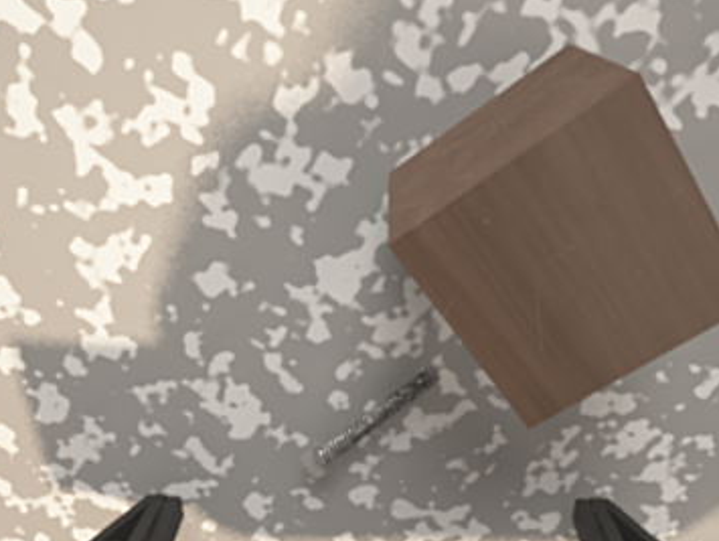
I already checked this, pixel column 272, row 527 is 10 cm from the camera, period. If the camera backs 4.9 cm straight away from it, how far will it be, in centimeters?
14.9
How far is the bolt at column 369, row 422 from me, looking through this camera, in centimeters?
8.8
